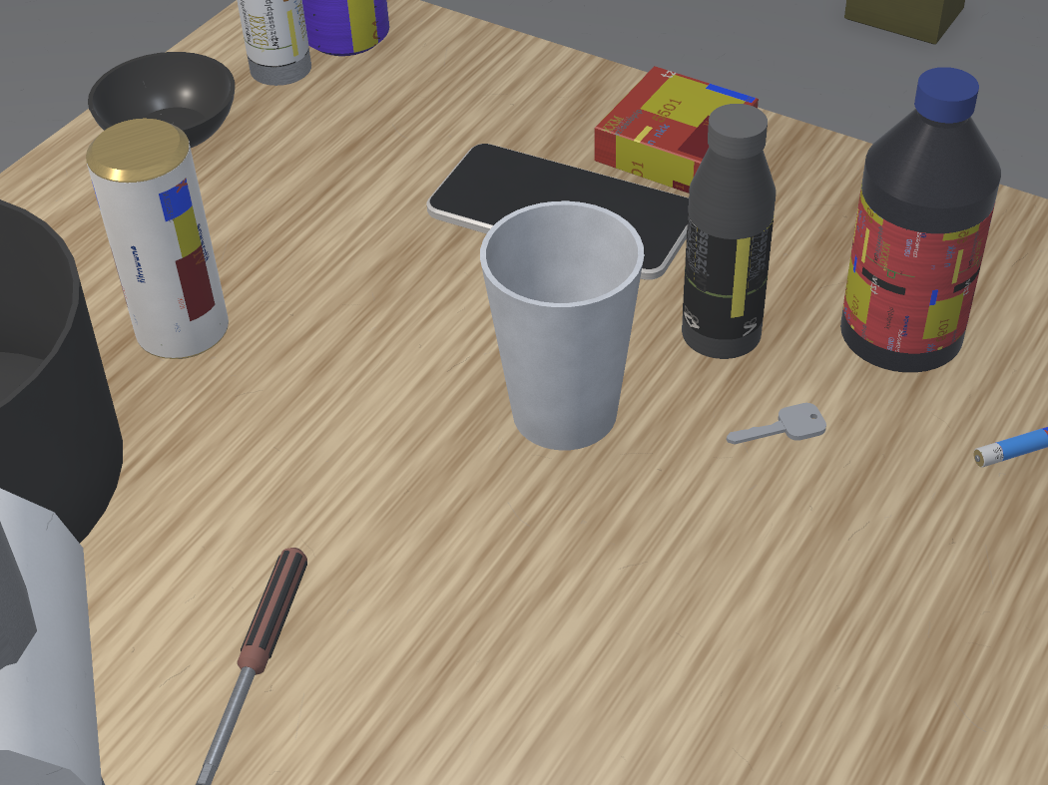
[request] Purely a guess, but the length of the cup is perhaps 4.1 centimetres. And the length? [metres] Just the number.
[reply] 0.129
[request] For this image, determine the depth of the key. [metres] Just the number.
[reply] 0.852
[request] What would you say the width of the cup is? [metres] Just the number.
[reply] 0.07
